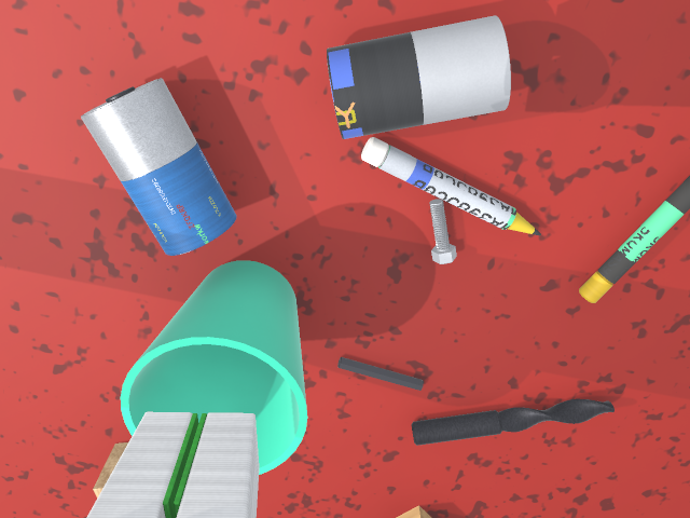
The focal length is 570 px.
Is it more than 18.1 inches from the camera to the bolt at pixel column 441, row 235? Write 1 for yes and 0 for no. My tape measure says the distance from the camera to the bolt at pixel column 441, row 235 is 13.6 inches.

0

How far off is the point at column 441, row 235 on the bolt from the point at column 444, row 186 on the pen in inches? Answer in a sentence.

The segment joining the point at column 444, row 186 on the pen and the point at column 441, row 235 on the bolt has a length of 1.3 inches.

